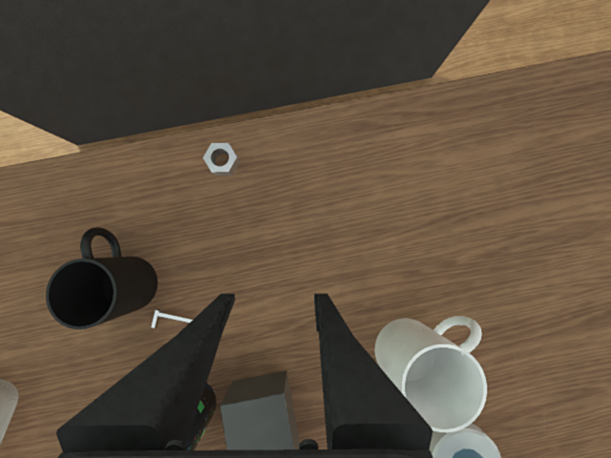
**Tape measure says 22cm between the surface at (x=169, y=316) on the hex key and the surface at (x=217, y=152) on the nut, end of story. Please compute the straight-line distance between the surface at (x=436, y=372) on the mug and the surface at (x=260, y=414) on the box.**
From the surface at (x=436, y=372) on the mug to the surface at (x=260, y=414) on the box it is 21.6cm.

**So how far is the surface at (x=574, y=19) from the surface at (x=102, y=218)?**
The distance from the surface at (x=574, y=19) to the surface at (x=102, y=218) is 163.4cm.

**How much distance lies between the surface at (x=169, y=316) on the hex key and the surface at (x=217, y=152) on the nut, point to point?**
The direct distance between the surface at (x=169, y=316) on the hex key and the surface at (x=217, y=152) on the nut works out to 22cm.

